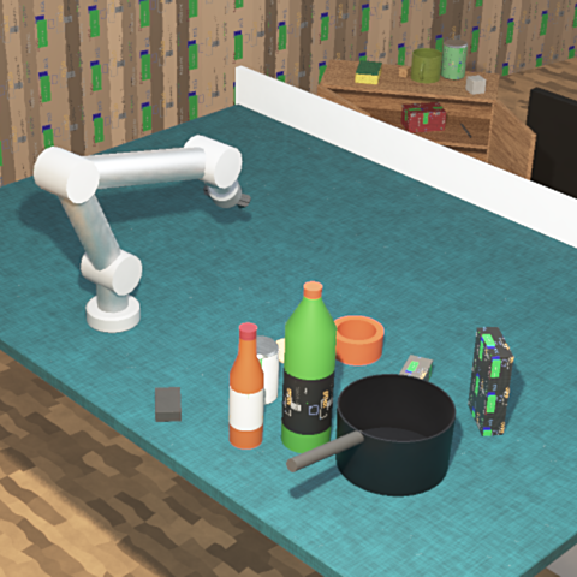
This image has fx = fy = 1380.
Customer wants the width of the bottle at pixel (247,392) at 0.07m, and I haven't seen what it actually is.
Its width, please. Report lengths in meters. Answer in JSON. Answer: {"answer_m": 0.06}
